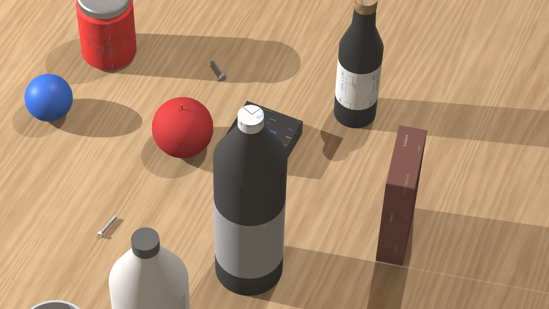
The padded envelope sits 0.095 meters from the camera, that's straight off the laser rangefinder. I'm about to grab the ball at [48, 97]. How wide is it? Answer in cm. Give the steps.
Depth ≈ 201.0 cm
Endpoints: (24, 97), (72, 97)
Apparent size = 72 - 24 = 48 px
Focal length ≈ 1460 px
True size = depth * apparent size / focal length = 201.0 * 48 / 1460 = 6.6 cm
